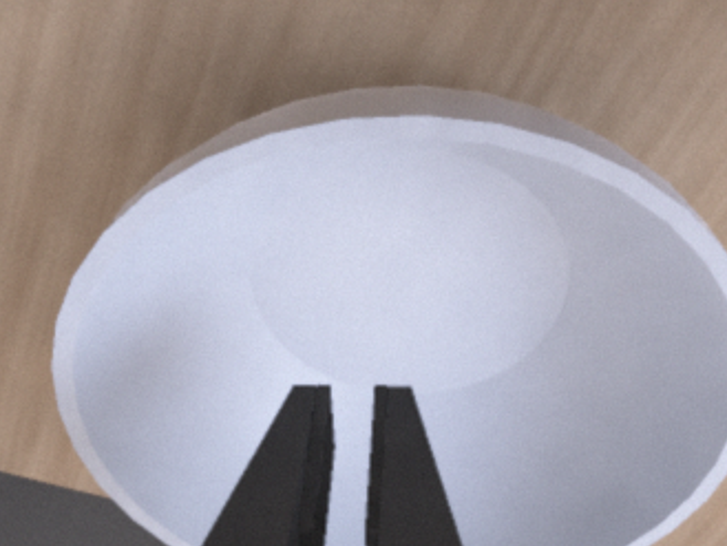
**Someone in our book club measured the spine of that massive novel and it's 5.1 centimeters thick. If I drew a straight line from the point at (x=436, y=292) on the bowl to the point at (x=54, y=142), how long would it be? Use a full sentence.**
In the real scene, the point at (x=436, y=292) on the bowl and the point at (x=54, y=142) are separated by 7.1 centimeters, point to point.

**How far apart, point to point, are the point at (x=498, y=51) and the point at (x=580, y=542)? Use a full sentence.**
Measured point to point, the point at (x=498, y=51) and the point at (x=580, y=542) are 9.1 centimeters apart.

